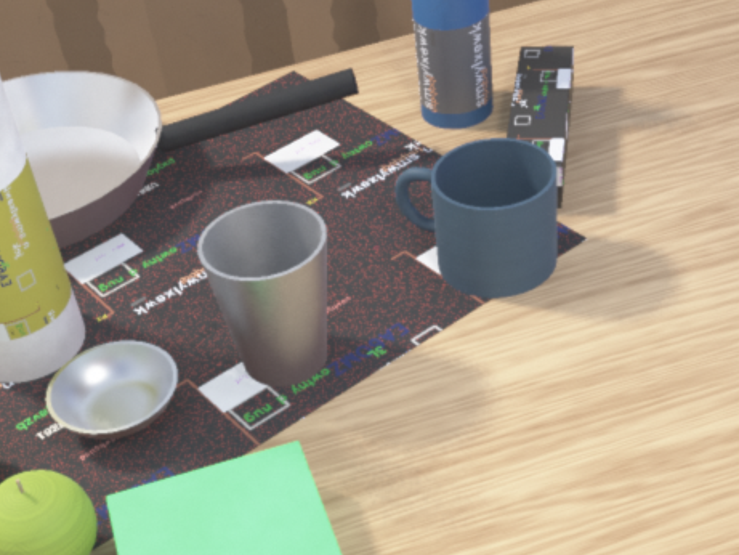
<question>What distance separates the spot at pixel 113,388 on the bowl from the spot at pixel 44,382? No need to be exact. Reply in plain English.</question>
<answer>Measured point to point, the spot at pixel 113,388 on the bowl and the spot at pixel 44,382 are 0.06 metres apart.</answer>
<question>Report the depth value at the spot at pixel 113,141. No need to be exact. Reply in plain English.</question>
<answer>The camera depth at the spot at pixel 113,141 is 1.16 metres.</answer>
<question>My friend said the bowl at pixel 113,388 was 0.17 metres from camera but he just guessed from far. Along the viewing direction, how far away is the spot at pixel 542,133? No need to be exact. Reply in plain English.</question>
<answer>Along the camera's viewing axis, the spot at pixel 542,133 is 1.03 metres out.</answer>
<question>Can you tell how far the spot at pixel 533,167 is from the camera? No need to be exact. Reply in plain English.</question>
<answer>The distance from the camera to the spot at pixel 533,167 is 0.96 metres.</answer>
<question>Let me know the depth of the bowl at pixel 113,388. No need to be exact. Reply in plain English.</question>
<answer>The distance from the camera to the bowl at pixel 113,388 is 0.9 metres.</answer>
